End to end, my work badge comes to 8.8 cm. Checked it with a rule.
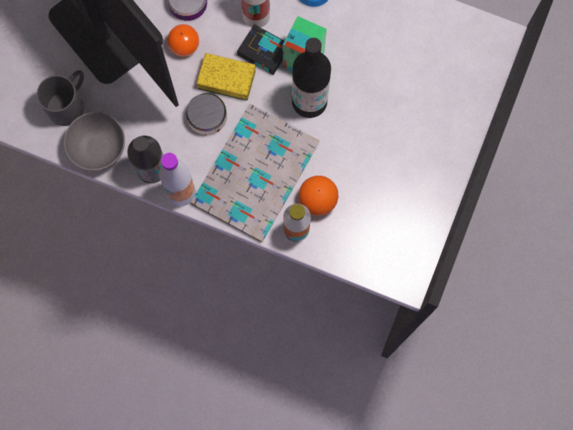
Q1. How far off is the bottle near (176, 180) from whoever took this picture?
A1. 196 cm.

